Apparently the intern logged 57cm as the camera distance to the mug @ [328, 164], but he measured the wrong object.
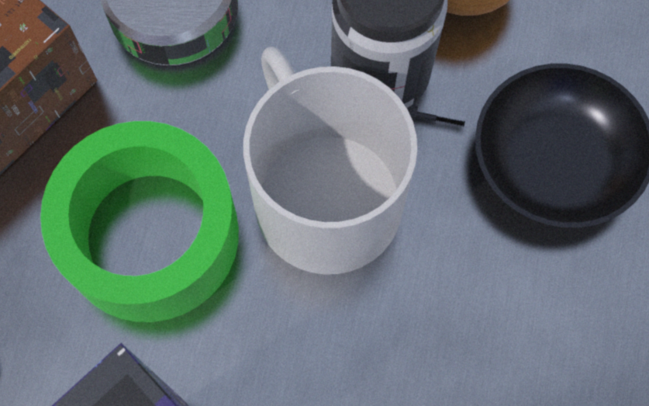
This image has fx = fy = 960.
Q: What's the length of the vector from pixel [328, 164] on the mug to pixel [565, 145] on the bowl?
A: Pixel [328, 164] on the mug and pixel [565, 145] on the bowl are 14cm apart.
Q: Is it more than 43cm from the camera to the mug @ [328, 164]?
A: Yes.
